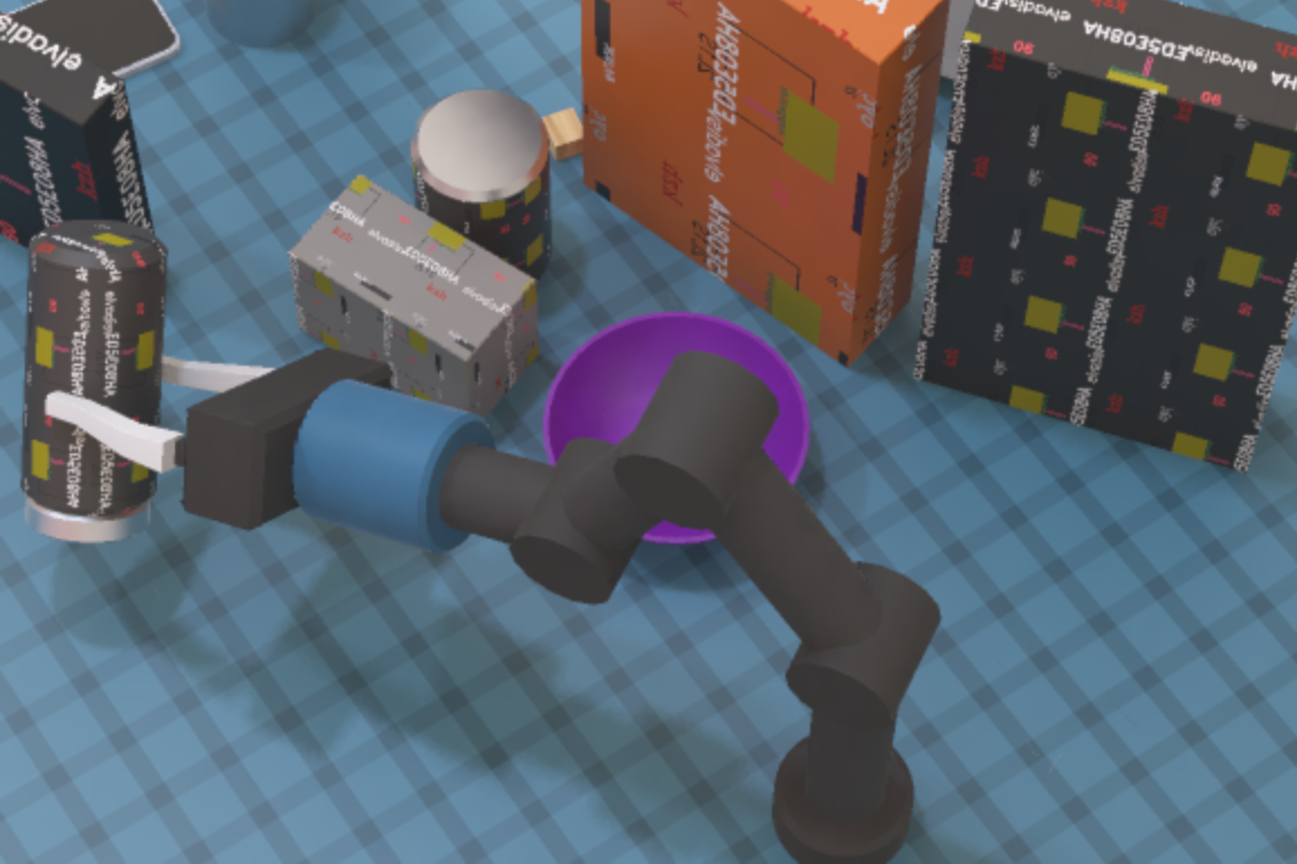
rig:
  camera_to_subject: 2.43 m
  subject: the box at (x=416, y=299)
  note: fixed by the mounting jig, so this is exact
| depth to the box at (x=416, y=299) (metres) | 2.43 |
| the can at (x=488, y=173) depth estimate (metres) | 2.44 |
